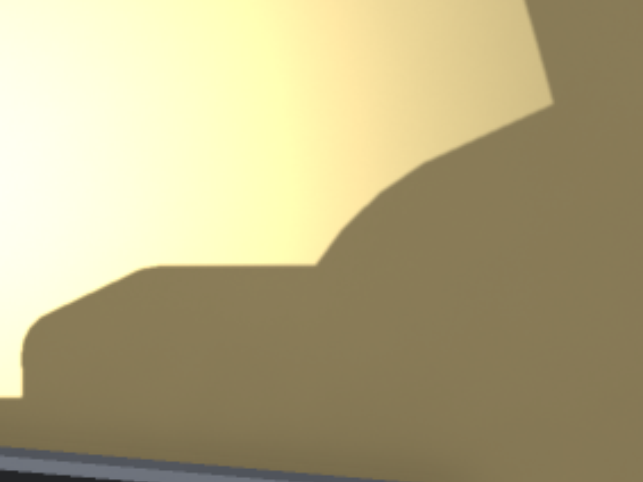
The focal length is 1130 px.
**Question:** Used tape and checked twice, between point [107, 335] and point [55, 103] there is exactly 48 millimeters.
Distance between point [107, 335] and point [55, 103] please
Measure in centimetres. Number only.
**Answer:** 4.8

